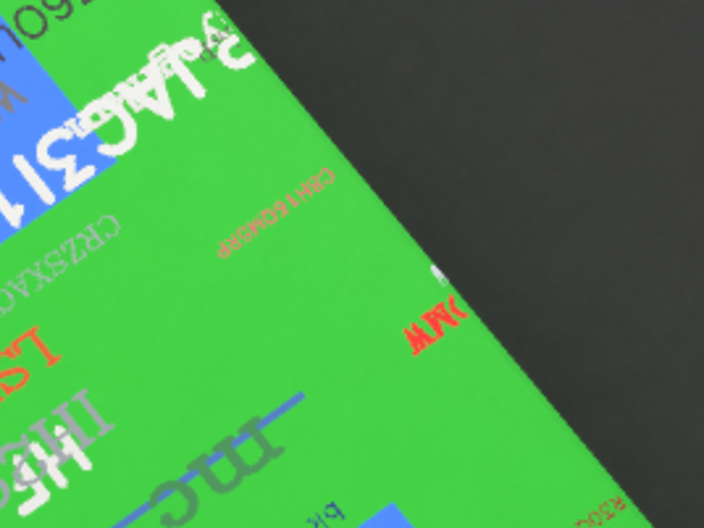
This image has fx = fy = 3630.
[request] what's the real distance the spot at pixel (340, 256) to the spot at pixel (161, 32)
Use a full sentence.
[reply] The spot at pixel (340, 256) and the spot at pixel (161, 32) are 3.6 centimeters apart.
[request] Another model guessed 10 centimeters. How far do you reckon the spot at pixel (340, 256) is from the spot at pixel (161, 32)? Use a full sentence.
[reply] The vector from the spot at pixel (340, 256) to the spot at pixel (161, 32) has a length of 3.6 centimeters.
